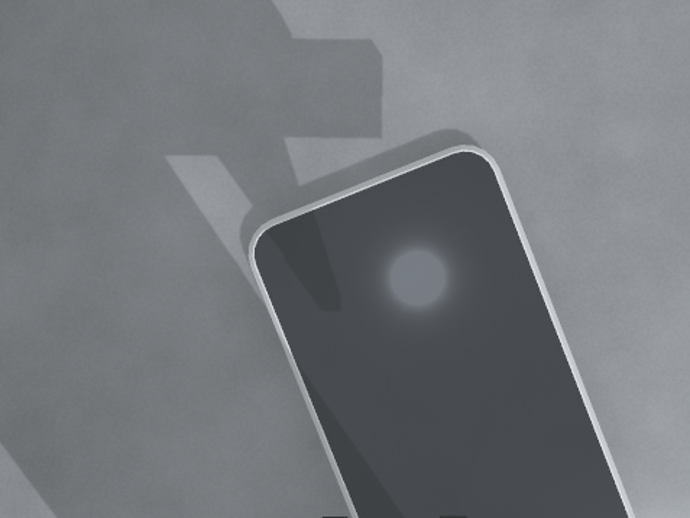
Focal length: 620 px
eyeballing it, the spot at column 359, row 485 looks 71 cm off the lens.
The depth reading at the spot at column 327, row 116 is 17.5 cm.
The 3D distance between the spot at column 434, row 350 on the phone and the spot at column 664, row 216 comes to 7.5 cm.
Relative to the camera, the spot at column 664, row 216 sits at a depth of 16.8 cm.
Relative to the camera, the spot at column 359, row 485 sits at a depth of 17.1 cm.
